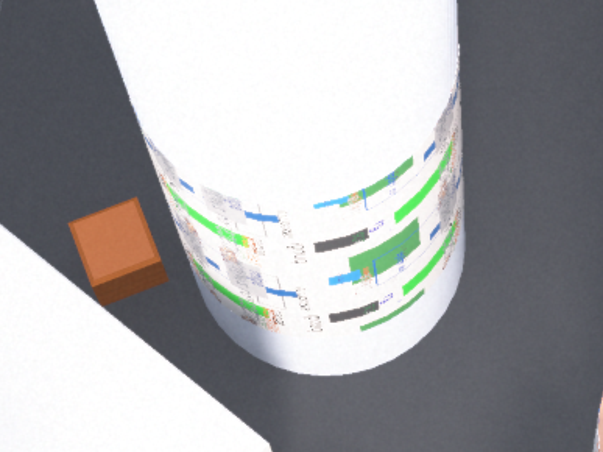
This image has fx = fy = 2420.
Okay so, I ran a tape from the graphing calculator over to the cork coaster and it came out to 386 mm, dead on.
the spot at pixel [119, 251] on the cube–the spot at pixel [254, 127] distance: 197 mm
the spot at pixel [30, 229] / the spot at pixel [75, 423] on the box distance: 130 mm
